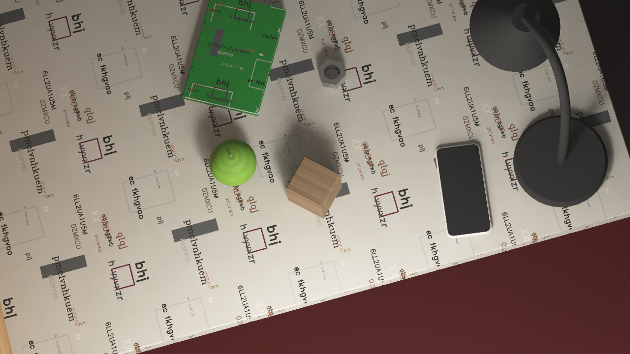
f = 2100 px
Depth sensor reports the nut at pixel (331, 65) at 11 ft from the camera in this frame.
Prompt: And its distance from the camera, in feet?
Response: 11 ft

